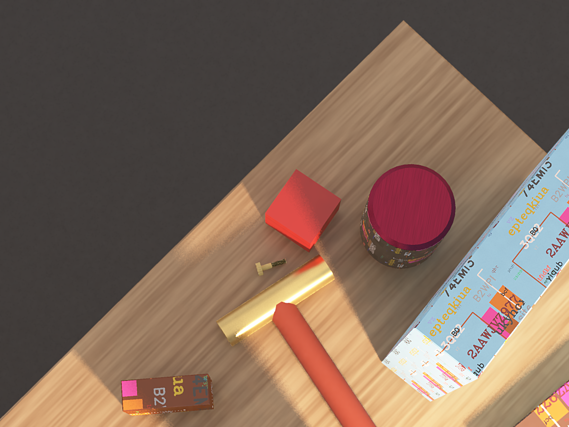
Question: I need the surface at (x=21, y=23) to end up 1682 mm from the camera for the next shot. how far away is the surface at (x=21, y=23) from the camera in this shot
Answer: Somewhere near 2264 mm.

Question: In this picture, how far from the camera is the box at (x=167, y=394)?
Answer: Approximately 1149 mm.

